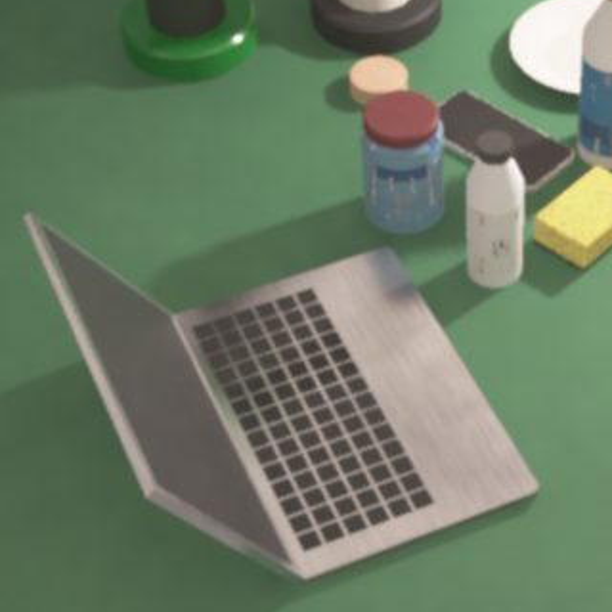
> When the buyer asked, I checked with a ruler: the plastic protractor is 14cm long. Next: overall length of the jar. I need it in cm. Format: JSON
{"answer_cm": 13}
